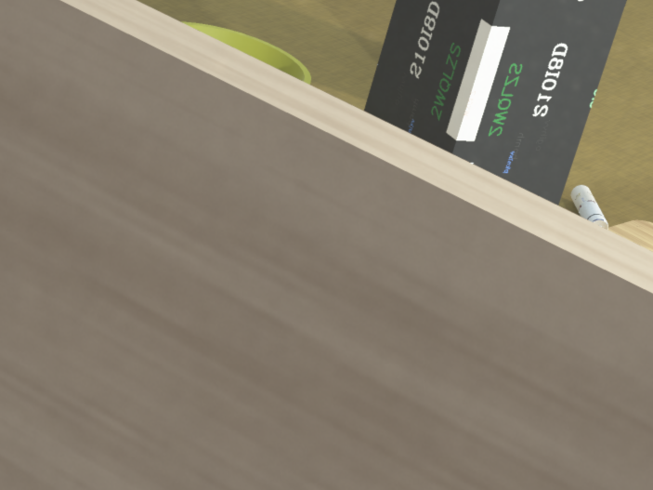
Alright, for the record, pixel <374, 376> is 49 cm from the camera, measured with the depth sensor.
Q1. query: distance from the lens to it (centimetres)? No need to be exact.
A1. 49 cm

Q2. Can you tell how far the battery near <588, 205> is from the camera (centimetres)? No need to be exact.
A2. 121 cm

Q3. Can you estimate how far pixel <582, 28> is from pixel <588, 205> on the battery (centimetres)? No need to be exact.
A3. 23 cm

